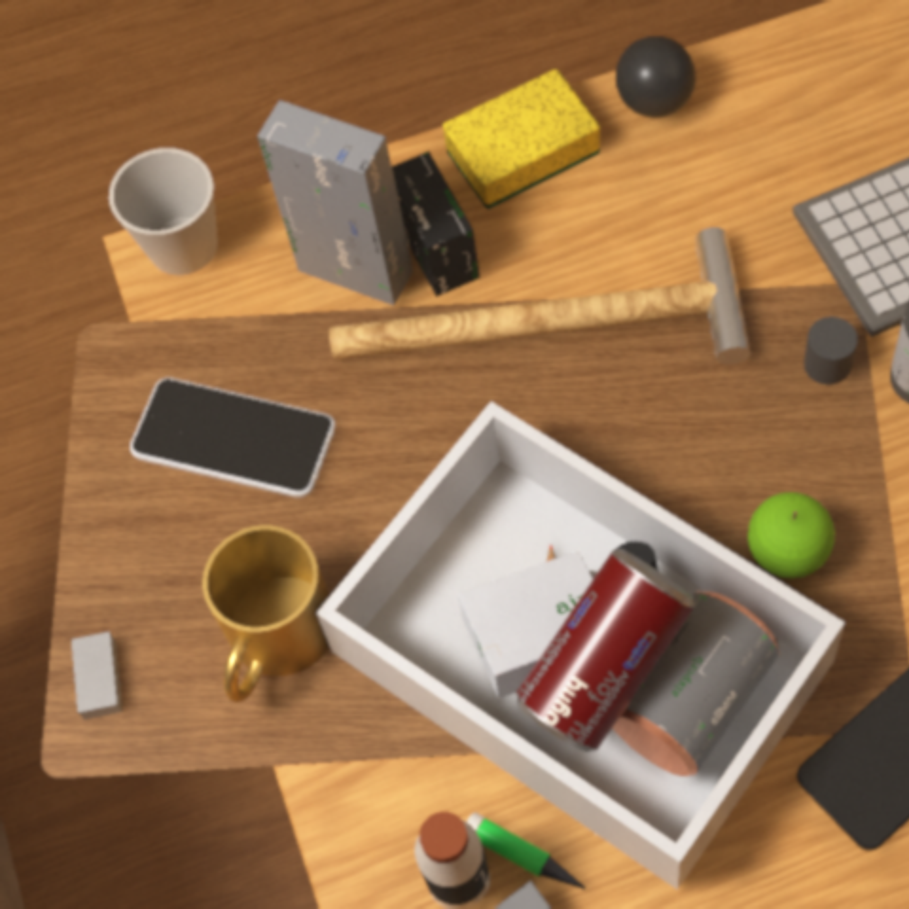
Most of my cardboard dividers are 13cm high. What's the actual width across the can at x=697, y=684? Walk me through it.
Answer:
Distance ~ 125.2 cm
Opposite edges: (660, 660), (737, 711)
Apparent size = sqrt((737 - 660)**2 + (711 - 660)**2) = 92 px
Focal length ~ 1850 px
True size = distance * apparent size / focal length = 125.2 * 92 / 1850 = 6.2 cm
